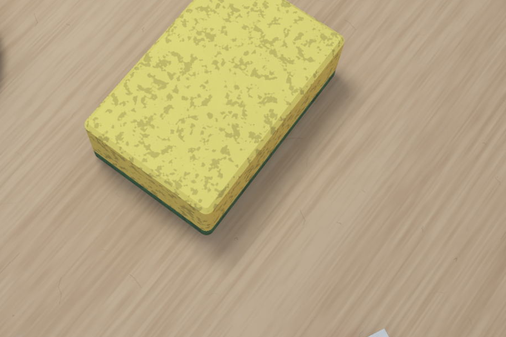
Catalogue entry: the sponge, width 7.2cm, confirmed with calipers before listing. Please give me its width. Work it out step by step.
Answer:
Real size ≈ 7.2 cm (given)
Answer: 7.2 cm
